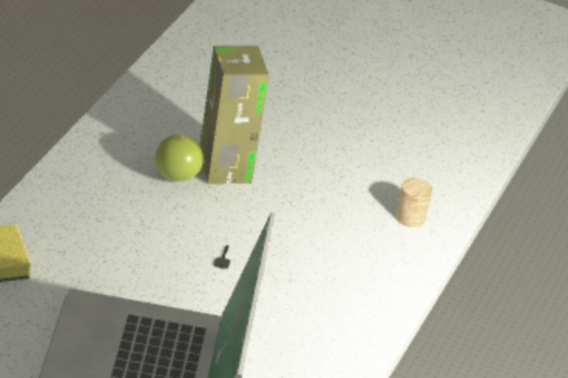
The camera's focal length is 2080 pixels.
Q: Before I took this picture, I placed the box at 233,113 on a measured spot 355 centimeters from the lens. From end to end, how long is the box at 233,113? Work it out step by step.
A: Depth ≈ 355.0 cm (your figure)
Edges: (224, 183), (243, 45)
Size in pixels = √((243 − 224)² + (183 − 45)²) = 139 px
Actual size = depth × size in pixels ÷ focal length = 355.0 × 139 ÷ 2080 = 23.7 cm
